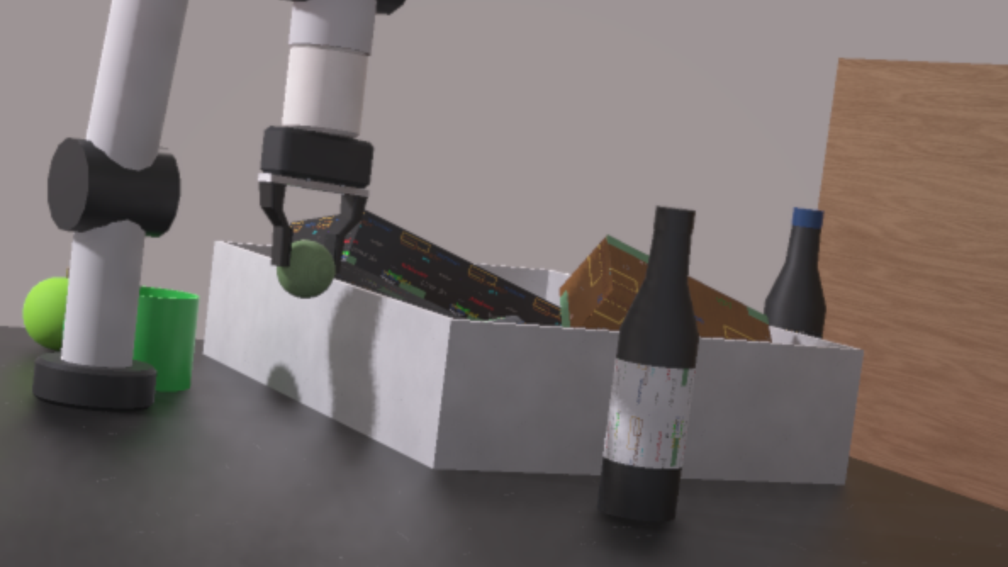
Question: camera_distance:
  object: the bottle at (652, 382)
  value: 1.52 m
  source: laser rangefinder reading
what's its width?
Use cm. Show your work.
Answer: Depth ≈ 152.0 cm (from the question)
Opposite edges: (617, 358), (694, 368)
Span in the image = √((694 - 617)² + (368 - 358)²) = 78 px
Focal length ≈ 2060 px
True span = depth · span in the image / focal length = 152.0 · 78 / 2060 = 5.8 cm
